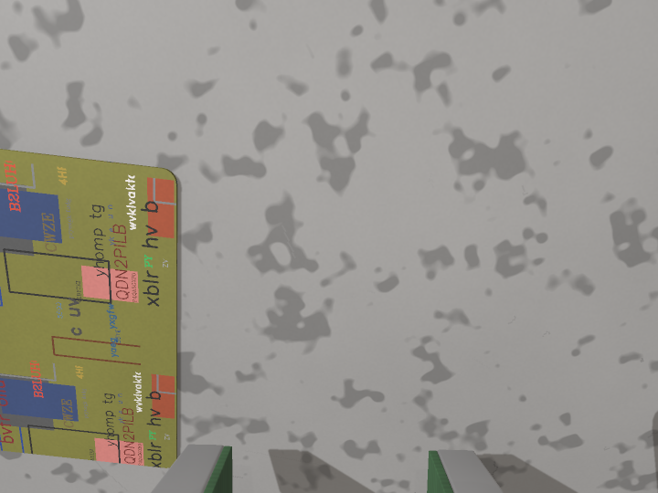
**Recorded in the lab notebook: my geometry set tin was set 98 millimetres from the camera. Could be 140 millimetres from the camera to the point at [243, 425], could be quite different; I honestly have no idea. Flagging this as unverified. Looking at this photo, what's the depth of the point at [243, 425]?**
122 millimetres

